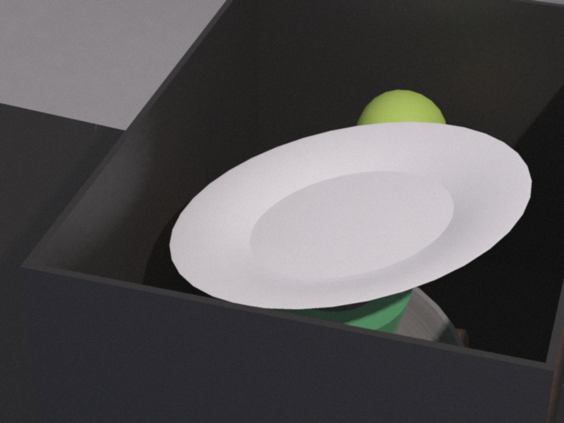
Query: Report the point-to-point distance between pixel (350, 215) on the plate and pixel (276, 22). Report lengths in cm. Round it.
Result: 24 cm or so.
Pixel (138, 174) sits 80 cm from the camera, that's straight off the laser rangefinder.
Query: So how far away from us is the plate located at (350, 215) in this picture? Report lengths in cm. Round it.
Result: Depth: 80 cm.
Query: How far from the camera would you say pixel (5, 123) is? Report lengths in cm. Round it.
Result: It's 122 cm away.
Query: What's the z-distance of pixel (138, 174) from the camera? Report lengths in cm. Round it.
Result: It's 80 cm.
